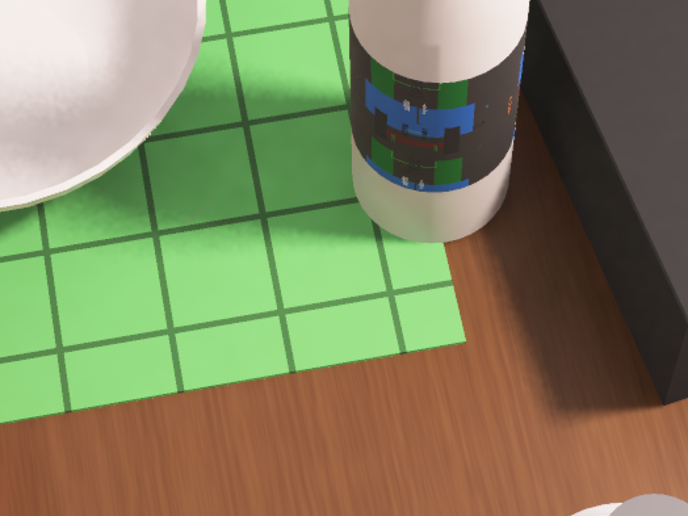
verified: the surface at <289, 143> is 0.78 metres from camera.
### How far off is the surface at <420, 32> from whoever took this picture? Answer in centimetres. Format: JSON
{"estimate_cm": 64.3}

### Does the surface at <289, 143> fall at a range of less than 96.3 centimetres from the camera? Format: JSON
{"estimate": true}

